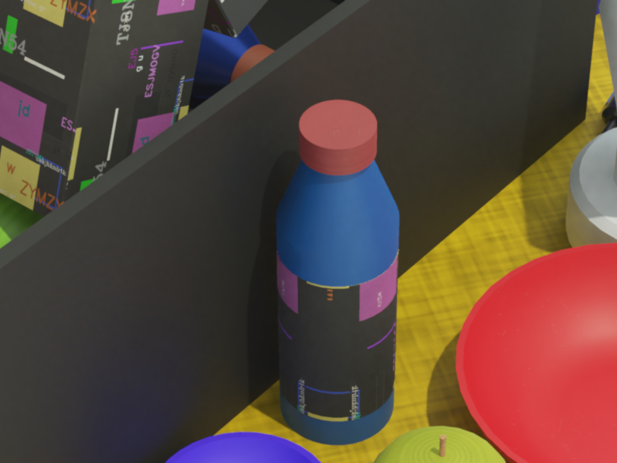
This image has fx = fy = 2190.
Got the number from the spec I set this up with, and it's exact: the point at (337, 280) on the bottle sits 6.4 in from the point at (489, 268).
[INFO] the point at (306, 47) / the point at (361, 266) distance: 3.5 in
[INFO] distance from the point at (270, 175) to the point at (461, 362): 4.6 in
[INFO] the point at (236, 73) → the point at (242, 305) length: 7.6 in
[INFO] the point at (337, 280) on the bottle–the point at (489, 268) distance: 6.4 in
